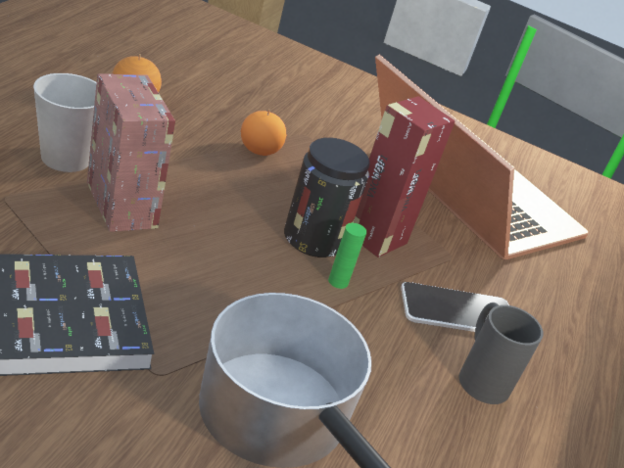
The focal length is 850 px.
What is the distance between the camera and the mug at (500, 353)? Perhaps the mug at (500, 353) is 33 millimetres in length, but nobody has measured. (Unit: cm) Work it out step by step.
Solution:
True span ≈ 12.3 cm
Edges: (471, 395), (520, 308)
Span in the image = √((520 − 471)² + (395 − 308)²) = 100 px
Distance = focal length × true span ÷ span in the image = 850 × 12.3 ÷ 100 = 104.5 cm
